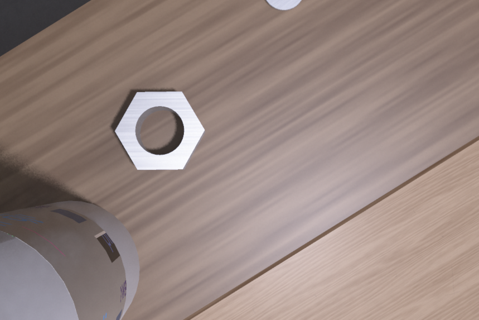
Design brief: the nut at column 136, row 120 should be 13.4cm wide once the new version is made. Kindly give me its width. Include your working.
Depth ~ 24.4 cm
Edges: (115, 130), (204, 130)
Apparent size = 204 - 115 = 89 px
Focal length ~ 590 px
Physical size = depth * apparent size / focal length = 24.4 * 89 / 590 = 3.7 cm
